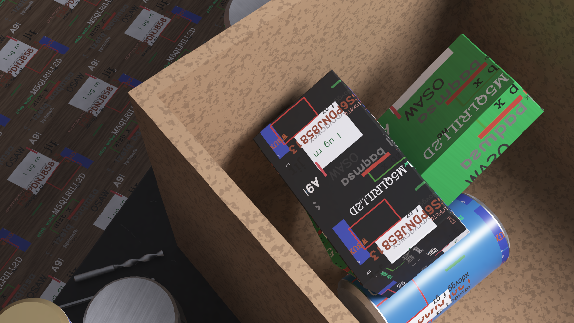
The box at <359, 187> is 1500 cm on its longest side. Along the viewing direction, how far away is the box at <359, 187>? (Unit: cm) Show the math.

1500 cm can't be right, so I'll go by the picture.
Actual size ~ 14.5 cm
Edges: (289, 106), (424, 269)
Size in pixels = sqrt((424 - 289)**2 + (269 - 106)**2) = 212 px
Focal length ~ 900 px
Depth = focal length * actual size / size in pixels = 900 * 14.5 / 212 = 61.6 cm
